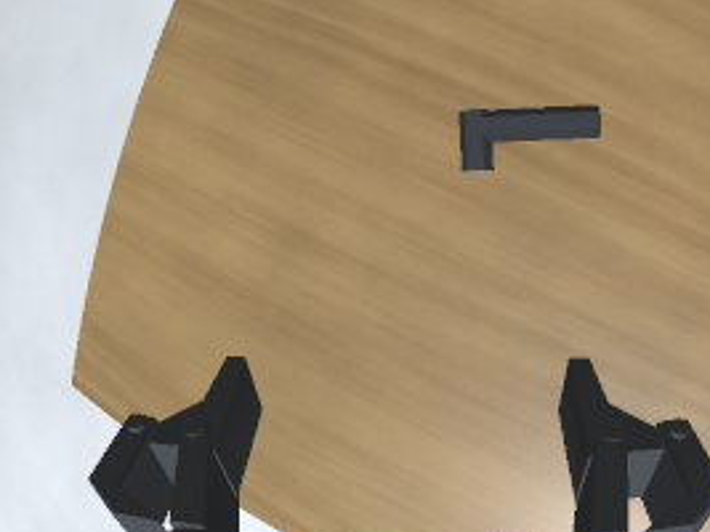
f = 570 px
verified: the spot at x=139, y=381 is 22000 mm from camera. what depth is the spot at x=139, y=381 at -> I think there's been a mix-up: it looks like 193 mm, not 22000 mm.
